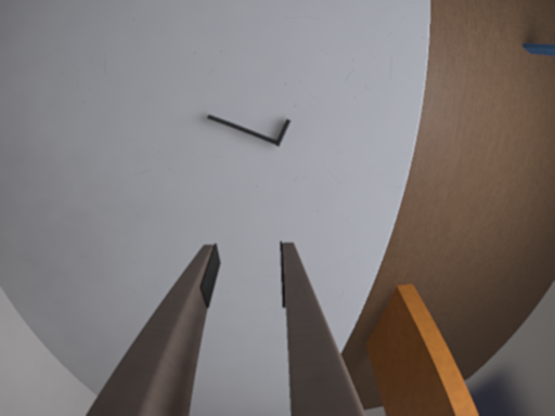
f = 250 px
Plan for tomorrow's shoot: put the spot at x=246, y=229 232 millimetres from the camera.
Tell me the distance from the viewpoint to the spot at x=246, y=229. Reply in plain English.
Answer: The camera is separated from the spot at x=246, y=229 by 252 millimetres.
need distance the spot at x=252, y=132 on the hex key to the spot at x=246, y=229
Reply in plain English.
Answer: The segment joining the spot at x=252, y=132 on the hex key and the spot at x=246, y=229 has a length of 100 millimetres.
